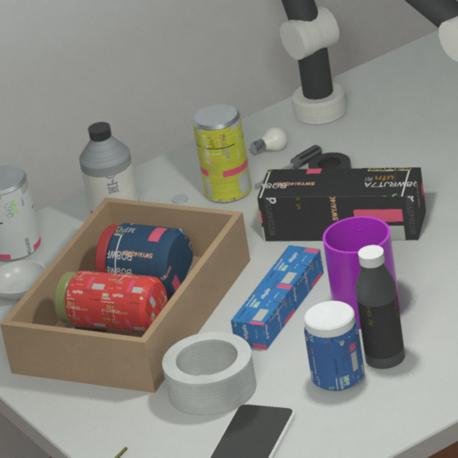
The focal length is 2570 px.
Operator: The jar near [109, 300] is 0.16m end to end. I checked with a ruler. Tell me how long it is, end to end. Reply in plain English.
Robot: 0.16m end to end.
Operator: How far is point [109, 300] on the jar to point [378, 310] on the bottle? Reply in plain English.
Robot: Straight line: 0.4m.
